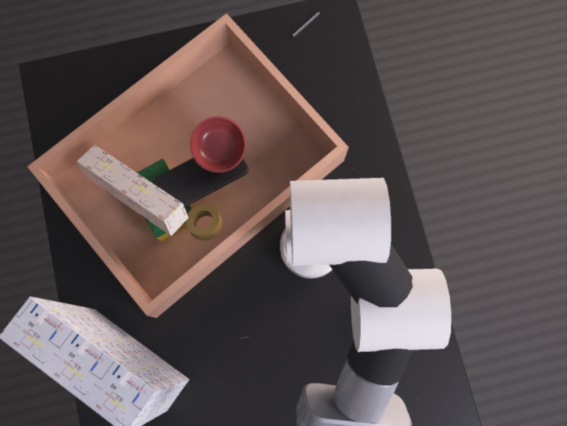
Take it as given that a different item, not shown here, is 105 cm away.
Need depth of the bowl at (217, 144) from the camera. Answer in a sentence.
The scene depth at the bowl at (217, 144) is 100.8 cm.
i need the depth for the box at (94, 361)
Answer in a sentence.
The depth of the box at (94, 361) is 73.6 cm.
